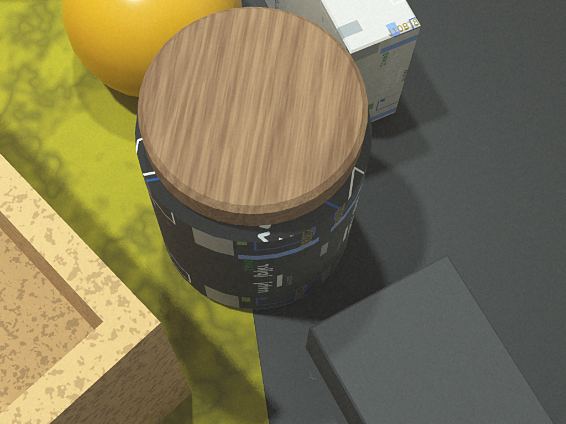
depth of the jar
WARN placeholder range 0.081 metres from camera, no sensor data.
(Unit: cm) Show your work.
Real size ≈ 7.6 cm
Edge pixels: (135, 144), (365, 170)
Apparent size = √((365 - 135)² + (170 - 144)²) = 231 px
Focal length ≈ 940 px
Depth = focal length × real size / apparent size = 940 × 7.6 / 231 = 30.9 cm
